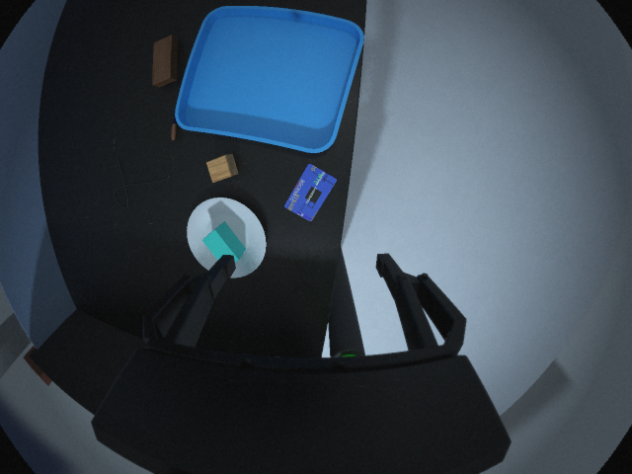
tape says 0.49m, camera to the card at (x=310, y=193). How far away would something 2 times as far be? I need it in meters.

0.98

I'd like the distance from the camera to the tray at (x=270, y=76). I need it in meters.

0.39

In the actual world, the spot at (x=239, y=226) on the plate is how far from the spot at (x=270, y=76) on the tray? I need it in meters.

0.35

